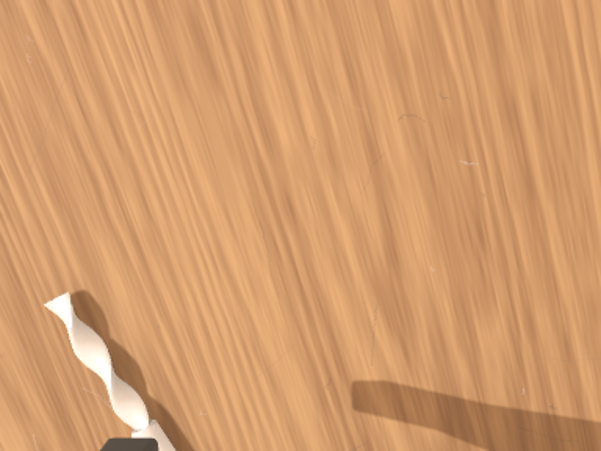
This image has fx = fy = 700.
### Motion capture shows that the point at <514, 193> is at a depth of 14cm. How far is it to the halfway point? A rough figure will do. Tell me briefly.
Going by the figure you gave, it's 7cm.

